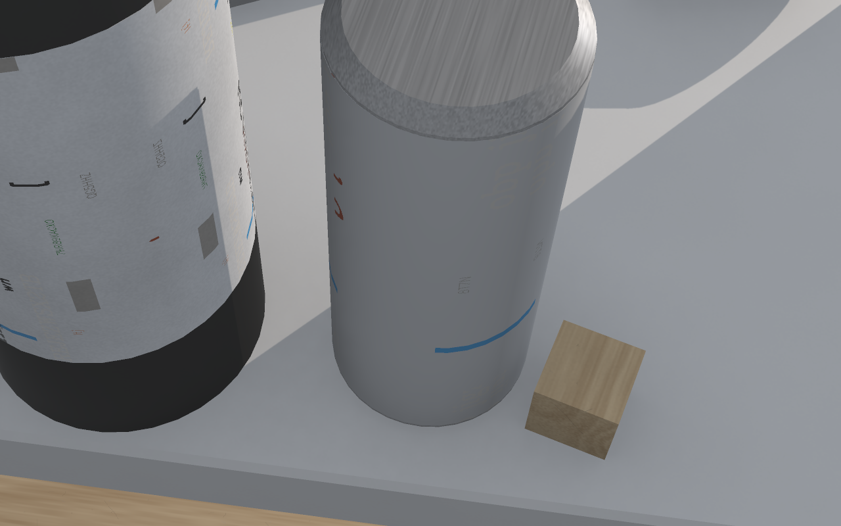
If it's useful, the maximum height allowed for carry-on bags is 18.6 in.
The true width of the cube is 0.9 in.
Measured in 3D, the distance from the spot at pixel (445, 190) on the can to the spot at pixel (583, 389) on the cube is 3.9 in.
